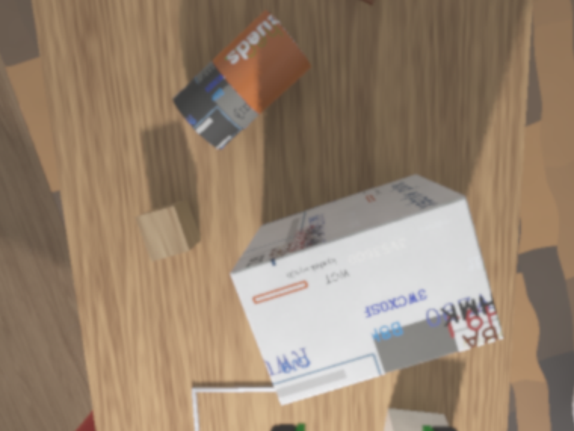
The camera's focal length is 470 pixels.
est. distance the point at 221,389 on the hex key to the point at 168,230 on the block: 10.4 centimeters
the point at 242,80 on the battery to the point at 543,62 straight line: 15.4 centimeters
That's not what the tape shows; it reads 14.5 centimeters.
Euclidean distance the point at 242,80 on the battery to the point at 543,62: 14.5 centimeters
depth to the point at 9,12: 24.2 centimeters
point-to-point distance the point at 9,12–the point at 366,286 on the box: 21.5 centimeters
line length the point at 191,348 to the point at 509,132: 20.3 centimeters
